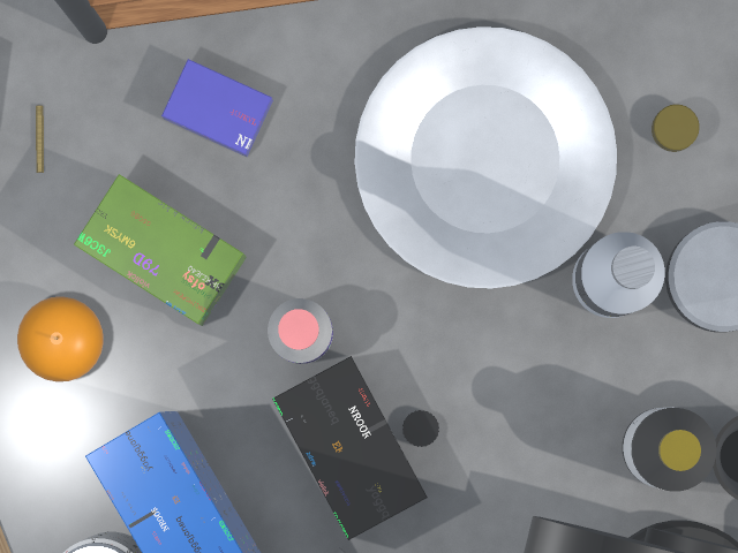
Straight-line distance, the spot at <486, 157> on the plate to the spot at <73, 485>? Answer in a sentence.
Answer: It's about 1.3 feet.
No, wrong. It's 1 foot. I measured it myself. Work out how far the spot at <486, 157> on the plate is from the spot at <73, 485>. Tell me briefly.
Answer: Straight line: 1 foot.
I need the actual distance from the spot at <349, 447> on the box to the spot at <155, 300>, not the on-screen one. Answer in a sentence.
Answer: I get 0.5 feet.
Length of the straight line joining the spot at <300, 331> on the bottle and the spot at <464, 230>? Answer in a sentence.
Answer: It comes to 0.5 feet.
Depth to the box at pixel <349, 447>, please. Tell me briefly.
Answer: Depth: 6 feet.
